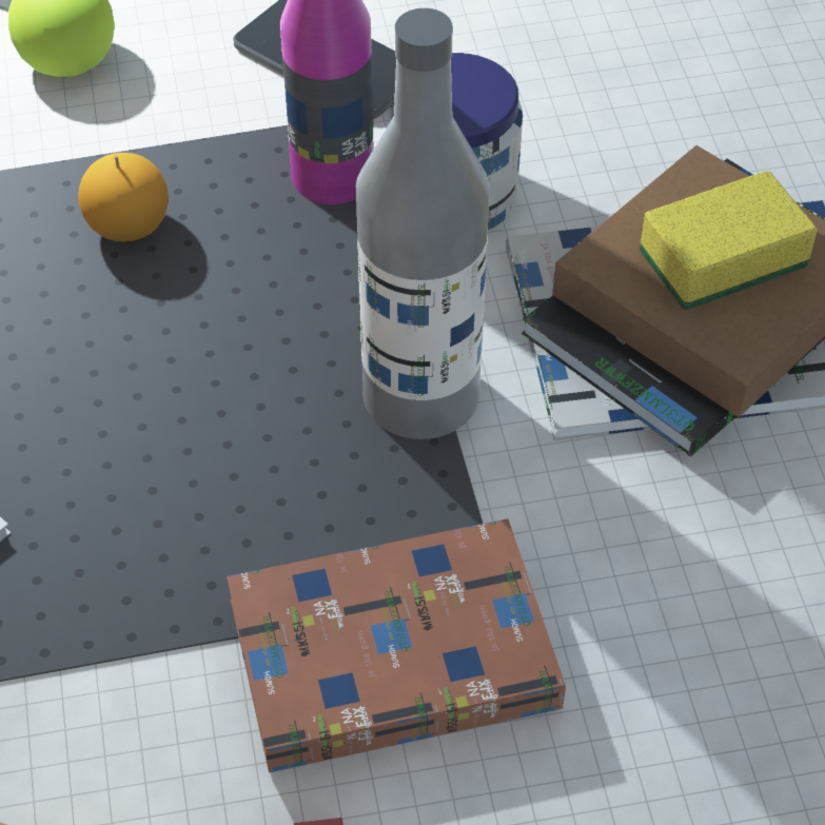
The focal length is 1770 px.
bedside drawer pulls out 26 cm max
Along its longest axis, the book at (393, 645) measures 17.2 cm.
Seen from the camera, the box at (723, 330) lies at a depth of 110.1 cm.
